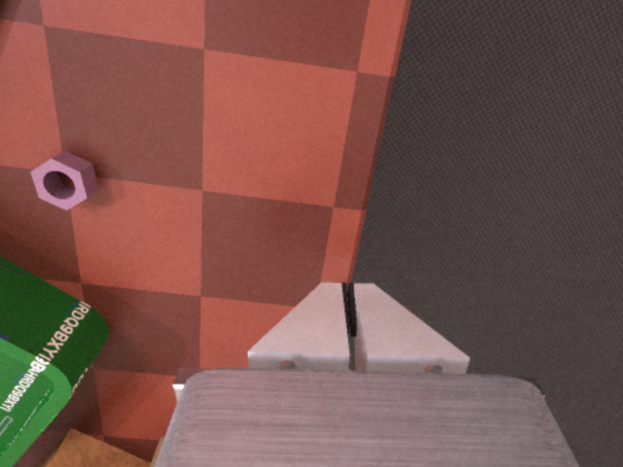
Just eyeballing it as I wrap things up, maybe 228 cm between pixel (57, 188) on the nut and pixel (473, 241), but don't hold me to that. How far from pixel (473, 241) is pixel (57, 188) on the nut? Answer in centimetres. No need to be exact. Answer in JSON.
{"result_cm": 120}
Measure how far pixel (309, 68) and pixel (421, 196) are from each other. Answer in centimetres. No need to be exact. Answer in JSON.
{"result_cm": 106}
